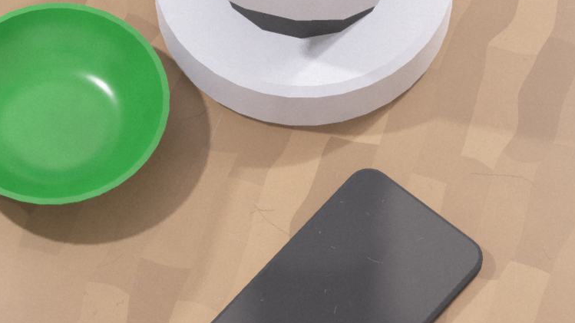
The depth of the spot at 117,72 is 4.7 feet.
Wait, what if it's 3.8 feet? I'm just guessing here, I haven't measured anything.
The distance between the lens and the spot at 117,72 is 4.7 feet.
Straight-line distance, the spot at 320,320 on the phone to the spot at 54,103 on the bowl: 0.6 feet.
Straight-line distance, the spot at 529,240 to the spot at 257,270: 0.4 feet.
